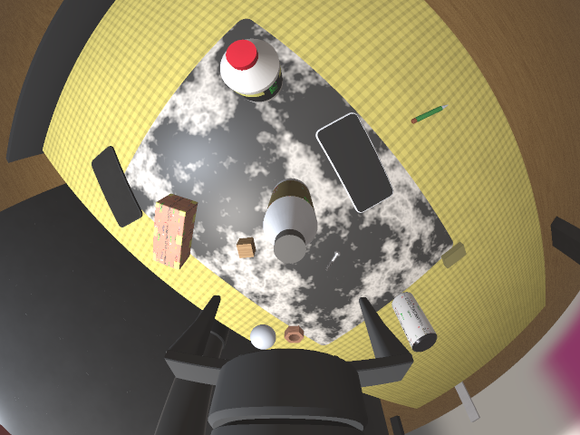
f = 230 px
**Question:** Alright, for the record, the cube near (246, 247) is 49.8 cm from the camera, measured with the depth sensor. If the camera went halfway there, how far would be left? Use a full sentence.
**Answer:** That would be 24.9 cm.

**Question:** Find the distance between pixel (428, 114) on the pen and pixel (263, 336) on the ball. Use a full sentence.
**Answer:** A straight line from pixel (428, 114) on the pen to pixel (263, 336) on the ball would be 67.3 cm long.

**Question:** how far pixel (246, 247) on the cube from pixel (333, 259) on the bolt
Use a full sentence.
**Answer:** As the crow flies, pixel (246, 247) on the cube to pixel (333, 259) on the bolt is 20.1 cm.

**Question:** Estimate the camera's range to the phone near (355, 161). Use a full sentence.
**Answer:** The phone near (355, 161) sits 45.1 cm from the camera.

